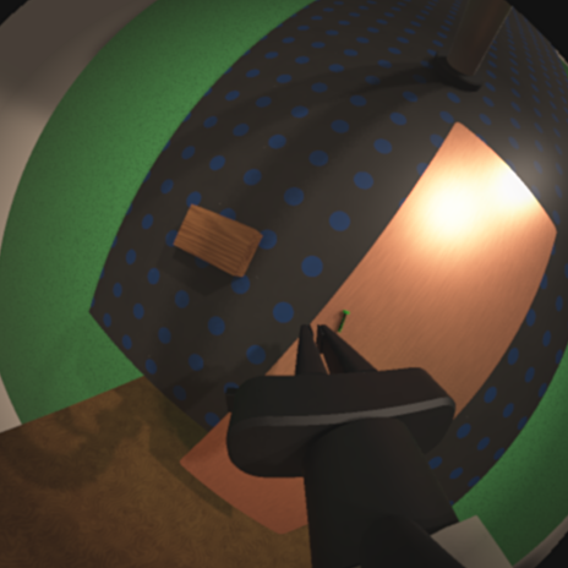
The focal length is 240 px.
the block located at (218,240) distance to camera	23.7 cm
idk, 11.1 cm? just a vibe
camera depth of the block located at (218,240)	23.7 cm
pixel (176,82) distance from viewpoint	107.2 cm
